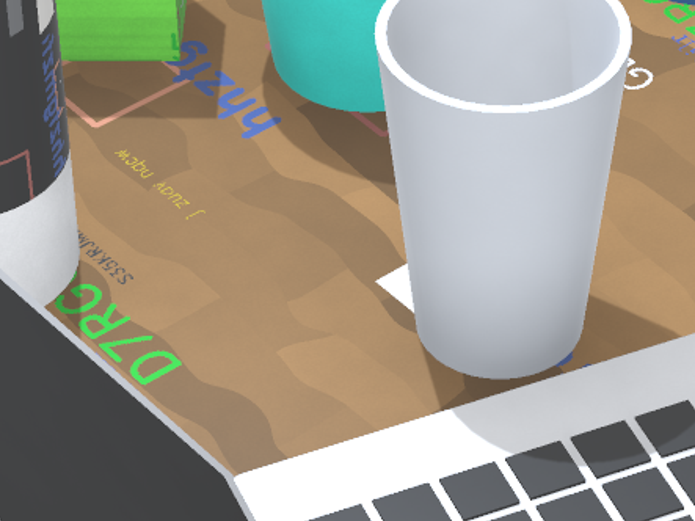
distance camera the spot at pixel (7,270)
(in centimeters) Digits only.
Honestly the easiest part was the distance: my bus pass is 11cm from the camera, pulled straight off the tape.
90.8
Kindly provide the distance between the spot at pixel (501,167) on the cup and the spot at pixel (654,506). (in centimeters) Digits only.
9.7
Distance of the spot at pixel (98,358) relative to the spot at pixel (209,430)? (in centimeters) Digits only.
8.3
